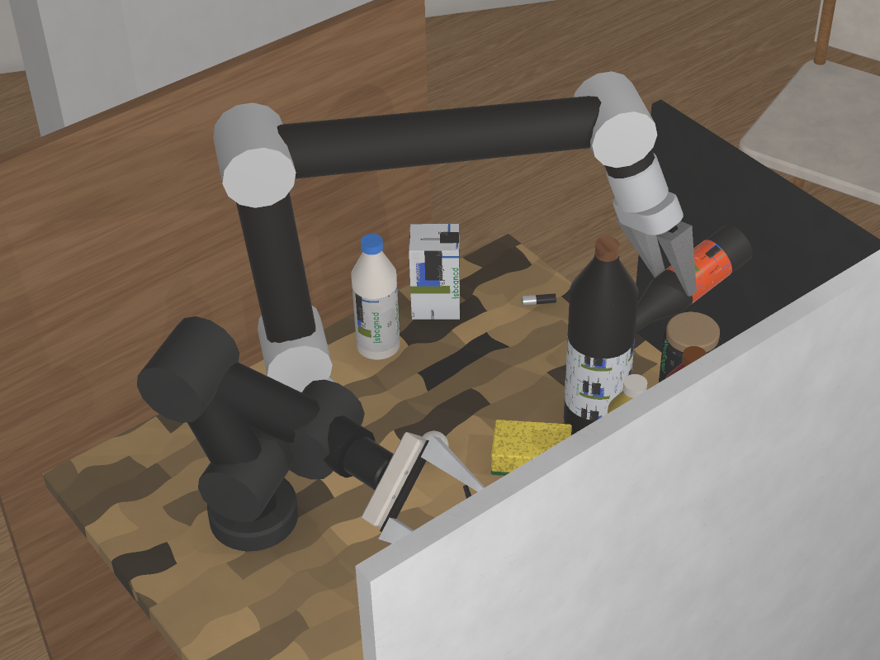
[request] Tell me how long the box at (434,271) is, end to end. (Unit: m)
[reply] My estimate is 0.14 m.
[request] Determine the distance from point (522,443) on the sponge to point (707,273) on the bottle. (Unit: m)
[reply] My estimate is 0.36 m.
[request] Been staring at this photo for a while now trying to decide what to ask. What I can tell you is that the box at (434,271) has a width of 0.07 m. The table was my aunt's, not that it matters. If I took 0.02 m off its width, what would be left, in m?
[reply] It works out to 0.05 m.
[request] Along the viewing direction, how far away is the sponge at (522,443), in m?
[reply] 2.03 m.
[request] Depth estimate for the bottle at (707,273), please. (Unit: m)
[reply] It's 2.11 m away.
